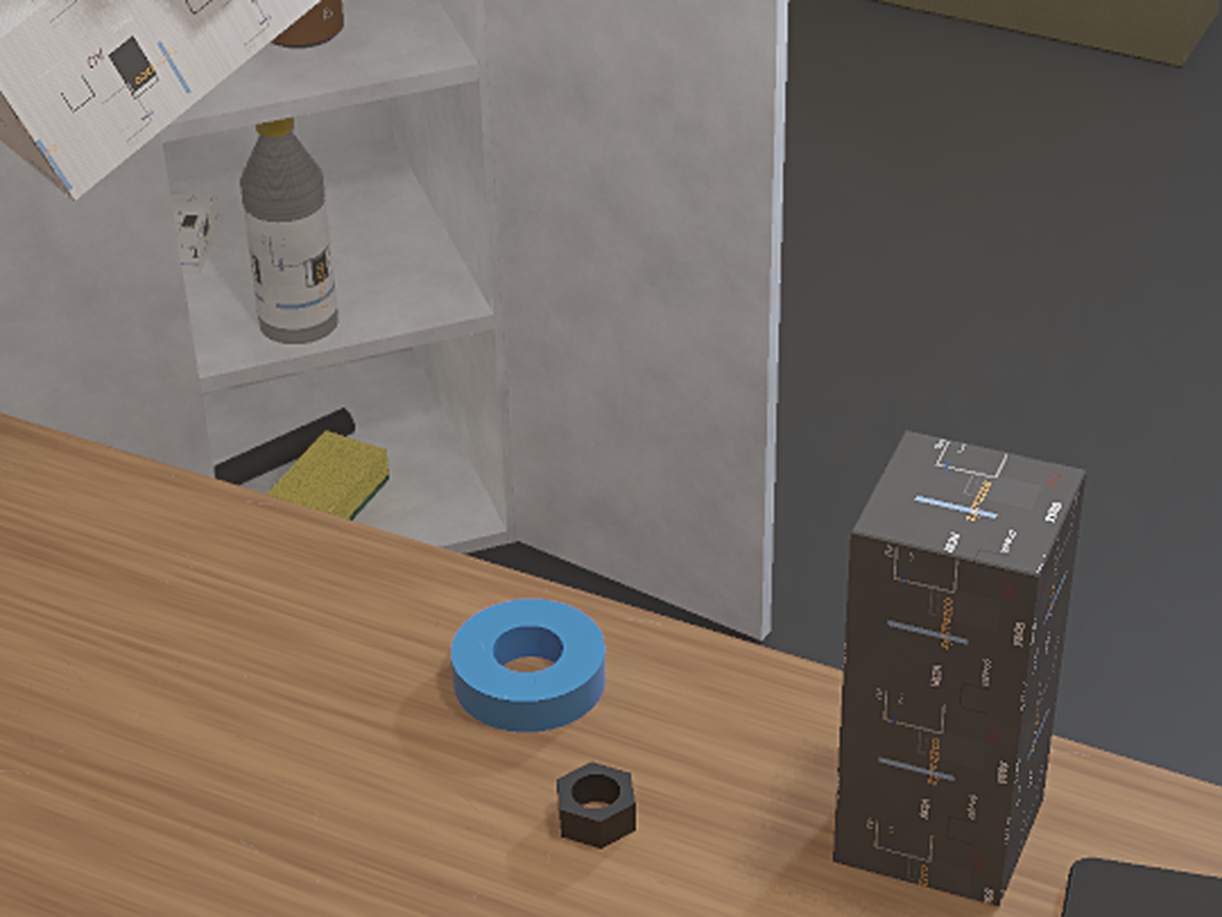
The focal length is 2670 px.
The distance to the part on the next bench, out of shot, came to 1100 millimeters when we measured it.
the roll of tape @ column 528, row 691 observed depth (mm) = 1184
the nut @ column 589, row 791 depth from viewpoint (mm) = 1156
